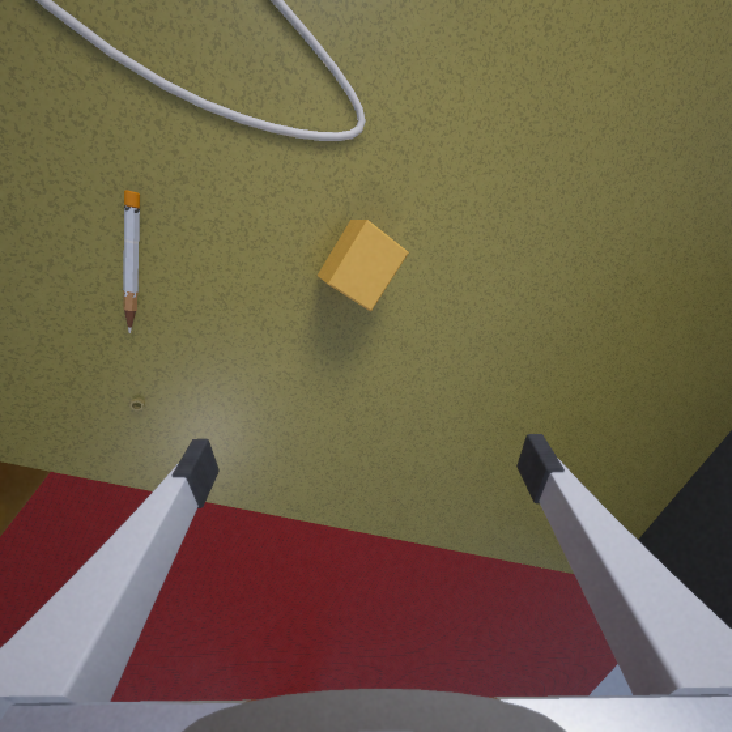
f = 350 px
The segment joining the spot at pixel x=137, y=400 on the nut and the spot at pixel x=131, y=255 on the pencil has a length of 0.122 m.
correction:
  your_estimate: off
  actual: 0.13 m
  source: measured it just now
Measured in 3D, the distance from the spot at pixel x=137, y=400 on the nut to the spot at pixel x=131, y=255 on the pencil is 0.13 m.
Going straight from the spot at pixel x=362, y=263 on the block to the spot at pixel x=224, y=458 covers 0.253 m.
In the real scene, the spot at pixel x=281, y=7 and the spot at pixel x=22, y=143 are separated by 0.204 m, point to point.
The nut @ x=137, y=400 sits 0.318 m from the camera.
